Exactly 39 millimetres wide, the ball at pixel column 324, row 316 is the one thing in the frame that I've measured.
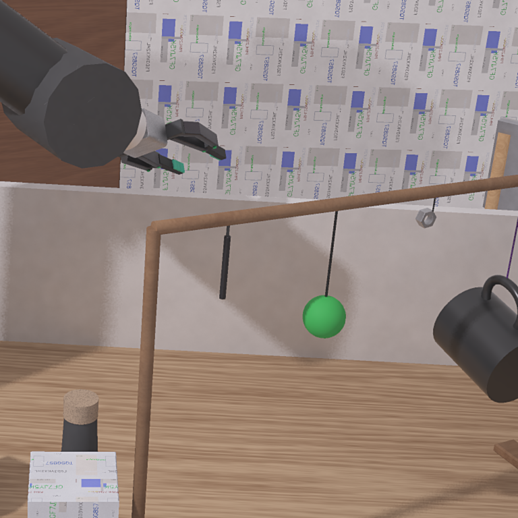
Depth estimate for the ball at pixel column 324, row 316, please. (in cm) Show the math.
True size ≈ 3.9 cm (your figure)
Edges: (304, 326), (343, 307)
Size in the image = √((343 − 304)² + (326 − 307)²) = 43 px
Focal length ≈ 1120 px
Depth = focal length × true size / size in the image = 1120 × 3.9 / 43 = 101.6 cm
